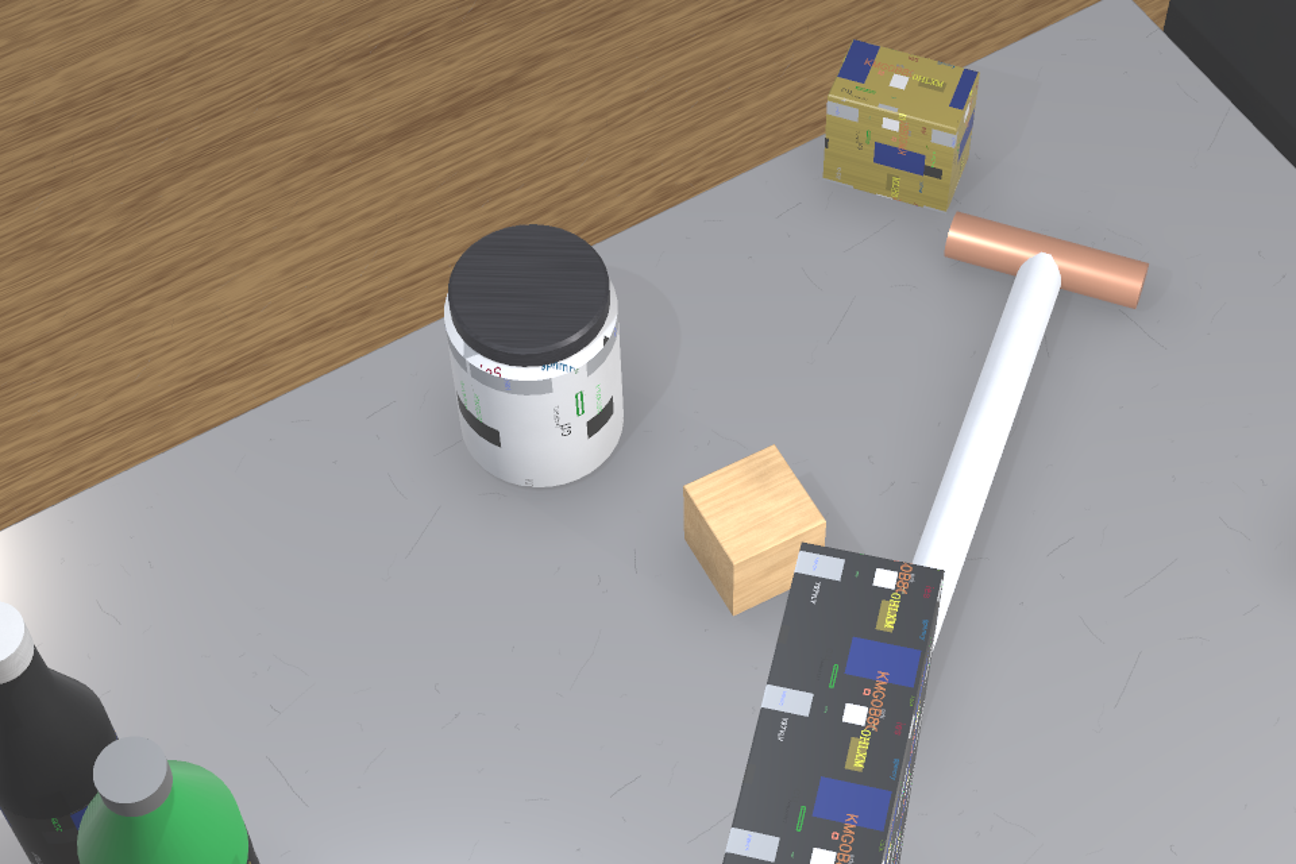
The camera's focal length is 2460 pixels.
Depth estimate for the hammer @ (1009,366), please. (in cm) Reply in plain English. Maybe 132 centimetres.
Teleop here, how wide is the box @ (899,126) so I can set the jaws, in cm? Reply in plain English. It's about 8 centimetres across.
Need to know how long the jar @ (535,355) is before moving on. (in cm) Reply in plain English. It comes to about 14 centimetres.
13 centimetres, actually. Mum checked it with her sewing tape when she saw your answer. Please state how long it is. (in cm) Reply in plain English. 13 centimetres, going by the figure you gave.
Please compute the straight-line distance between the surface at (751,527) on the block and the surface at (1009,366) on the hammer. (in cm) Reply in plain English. I get 17 centimetres.
